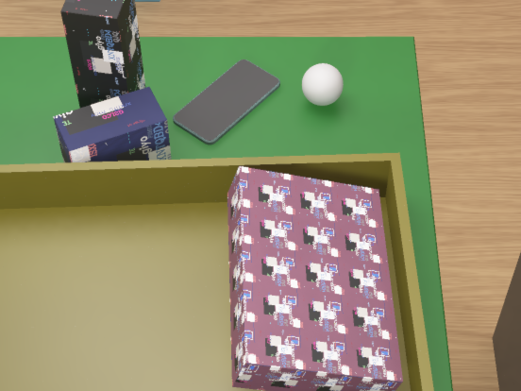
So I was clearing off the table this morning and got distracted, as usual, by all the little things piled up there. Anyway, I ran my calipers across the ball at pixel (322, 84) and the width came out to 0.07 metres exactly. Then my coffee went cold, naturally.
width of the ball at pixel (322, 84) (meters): 0.07
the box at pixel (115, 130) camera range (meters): 1.72
